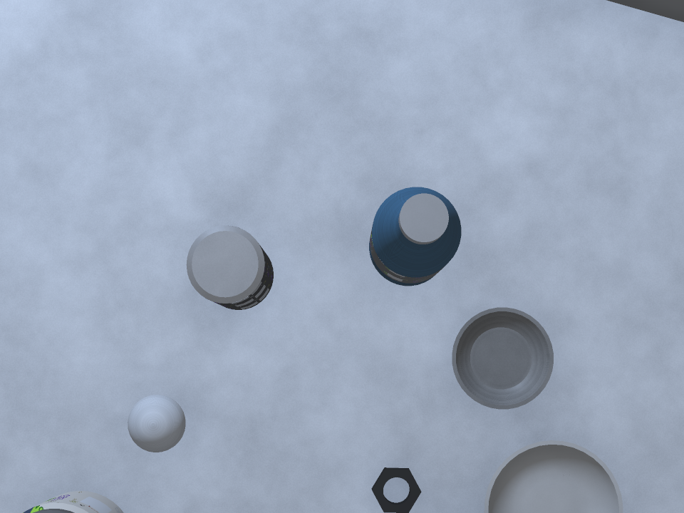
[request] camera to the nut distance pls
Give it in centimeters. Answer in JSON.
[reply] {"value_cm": 110.5}
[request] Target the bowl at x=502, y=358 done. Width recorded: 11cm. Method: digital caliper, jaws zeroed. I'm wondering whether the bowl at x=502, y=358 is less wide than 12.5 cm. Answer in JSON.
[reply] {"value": true}
